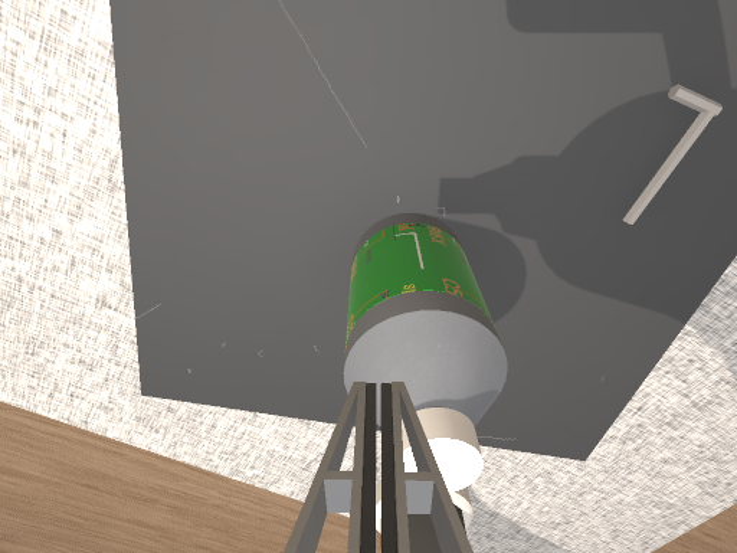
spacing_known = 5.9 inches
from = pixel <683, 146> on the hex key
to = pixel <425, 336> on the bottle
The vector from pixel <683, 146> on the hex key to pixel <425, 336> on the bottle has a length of 5.9 inches.
